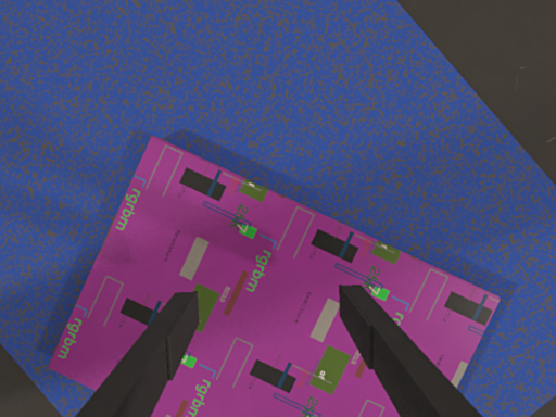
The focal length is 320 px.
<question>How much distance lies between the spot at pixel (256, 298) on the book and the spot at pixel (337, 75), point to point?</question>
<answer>Somewhere around 5 inches.</answer>
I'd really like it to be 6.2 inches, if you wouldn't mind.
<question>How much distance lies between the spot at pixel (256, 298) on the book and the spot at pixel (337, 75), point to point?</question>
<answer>They're about 5 inches apart.</answer>
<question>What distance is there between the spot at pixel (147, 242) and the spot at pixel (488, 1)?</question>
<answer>8.8 inches or so.</answer>
